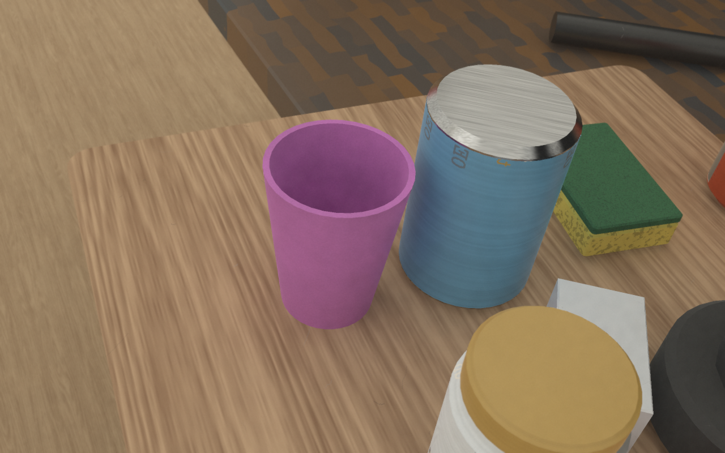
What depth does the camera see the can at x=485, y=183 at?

34.6 centimeters.

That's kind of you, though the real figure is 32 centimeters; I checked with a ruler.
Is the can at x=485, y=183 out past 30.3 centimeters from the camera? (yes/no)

Yes.

